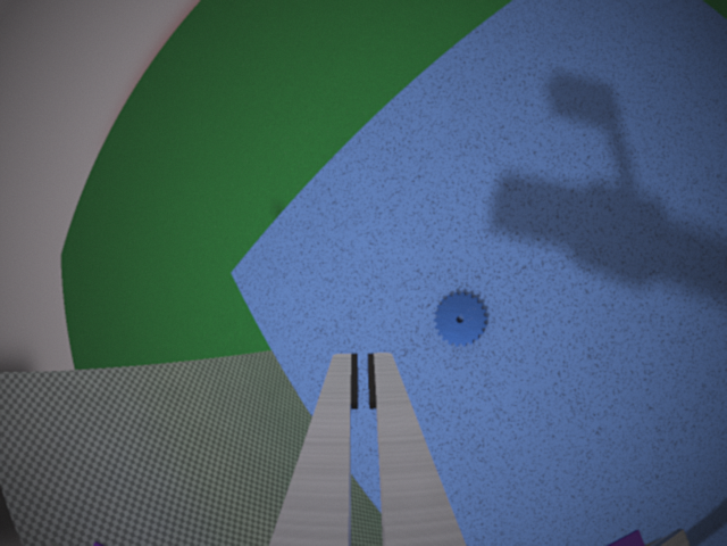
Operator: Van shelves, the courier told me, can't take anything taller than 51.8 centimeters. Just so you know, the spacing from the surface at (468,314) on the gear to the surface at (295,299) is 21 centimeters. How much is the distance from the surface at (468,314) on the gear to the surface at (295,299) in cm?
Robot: 21 centimeters
